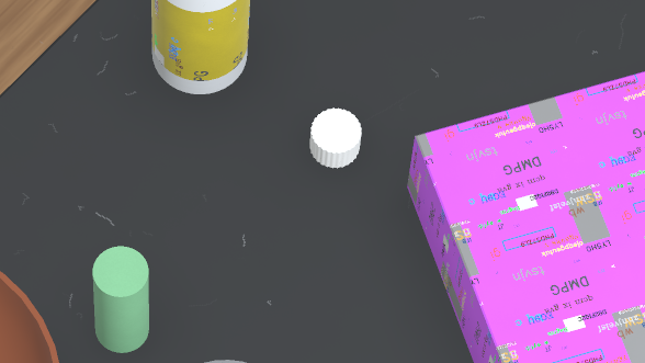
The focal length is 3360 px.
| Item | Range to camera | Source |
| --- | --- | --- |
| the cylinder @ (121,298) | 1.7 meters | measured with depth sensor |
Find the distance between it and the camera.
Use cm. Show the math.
Depth ~ 170.0 cm (your figure)
Answer: 170.0 cm
